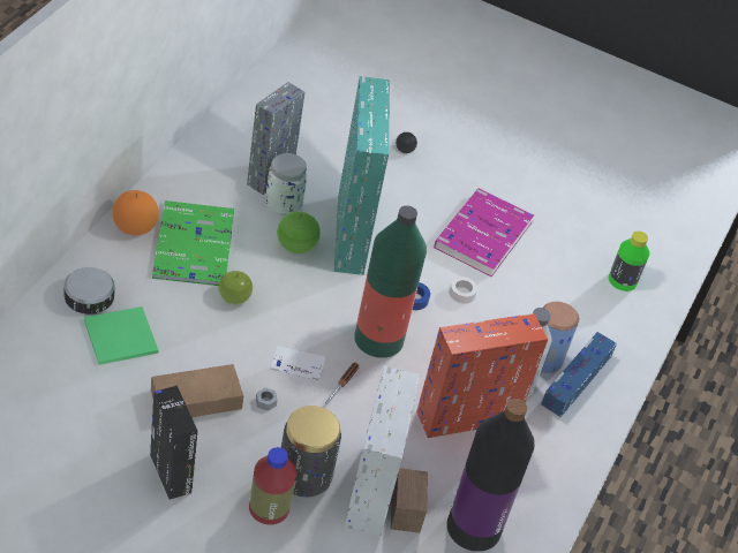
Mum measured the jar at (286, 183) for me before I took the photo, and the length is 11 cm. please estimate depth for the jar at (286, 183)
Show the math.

Real span ≈ 11.0 cm (given)
Edge pixels: (282, 212), (290, 154)
Apparent span = √((290 - 282)² + (212 - 154)²) = 59 px
Focal length ≈ 1440 px
Depth = focal length × real span / apparent span = 1440 × 11.0 / 59 = 268.5 cm
